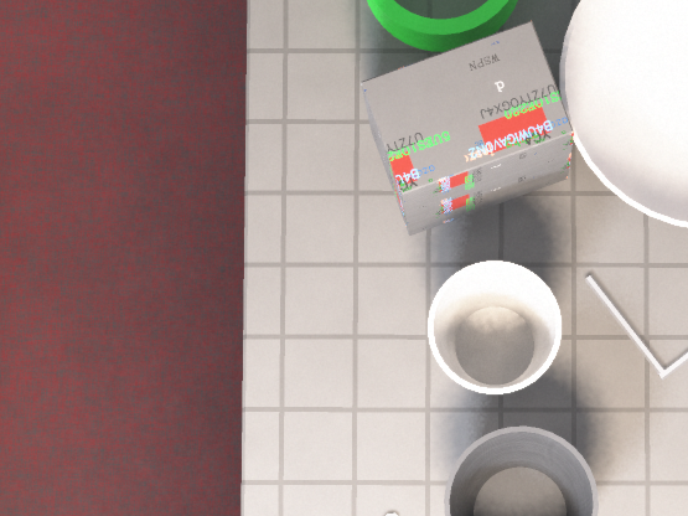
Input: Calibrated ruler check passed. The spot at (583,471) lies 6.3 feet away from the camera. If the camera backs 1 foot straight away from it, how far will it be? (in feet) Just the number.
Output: 7.3
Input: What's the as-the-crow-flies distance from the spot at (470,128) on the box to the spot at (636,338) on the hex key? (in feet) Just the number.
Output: 0.7
